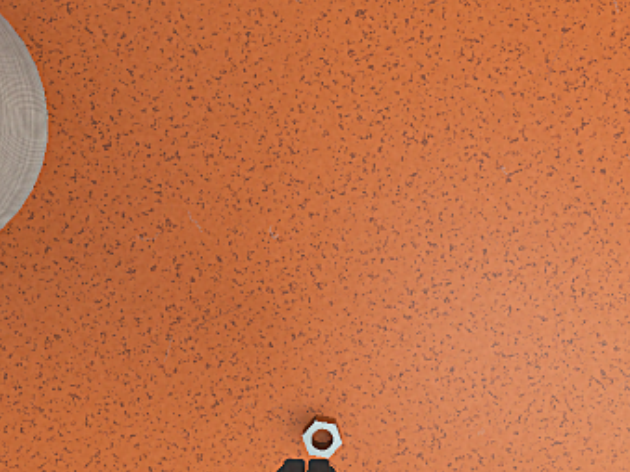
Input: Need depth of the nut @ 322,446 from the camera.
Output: 8.2 inches
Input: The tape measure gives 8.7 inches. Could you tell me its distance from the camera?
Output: 8.7 inches
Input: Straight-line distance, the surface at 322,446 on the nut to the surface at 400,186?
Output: 4.2 inches
